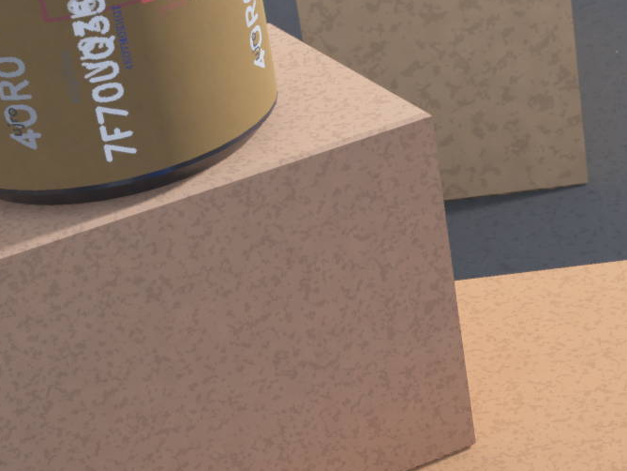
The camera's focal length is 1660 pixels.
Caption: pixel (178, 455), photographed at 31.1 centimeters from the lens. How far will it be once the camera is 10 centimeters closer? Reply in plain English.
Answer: Going by the figure you gave, it's 21.1 centimeters.
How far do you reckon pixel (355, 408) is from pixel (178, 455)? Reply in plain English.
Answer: Between pixel (355, 408) and pixel (178, 455), the distance is 3.7 centimeters.
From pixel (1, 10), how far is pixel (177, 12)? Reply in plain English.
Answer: A string stretched from pixel (1, 10) to pixel (177, 12) would measure 3 centimeters.
